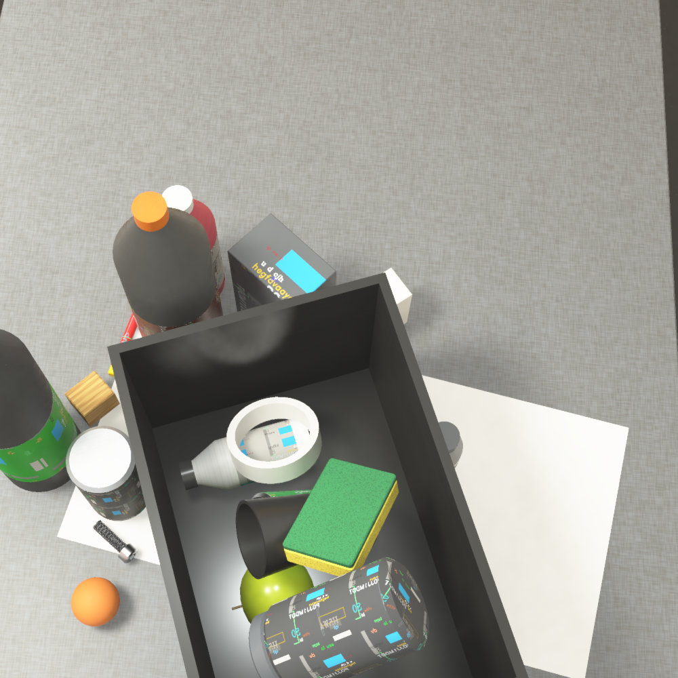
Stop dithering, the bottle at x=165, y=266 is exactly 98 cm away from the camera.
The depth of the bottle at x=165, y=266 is 98 cm.
